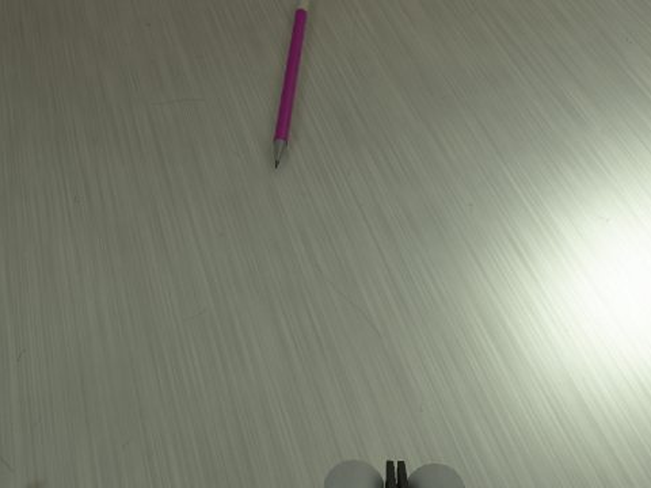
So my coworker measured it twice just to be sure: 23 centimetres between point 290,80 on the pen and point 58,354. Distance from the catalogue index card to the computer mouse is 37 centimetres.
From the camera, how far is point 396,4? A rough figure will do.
47 centimetres from the camera.
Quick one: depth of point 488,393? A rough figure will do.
That's 31 centimetres.
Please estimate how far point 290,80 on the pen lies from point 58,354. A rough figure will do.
23 centimetres, going by the figure you gave.
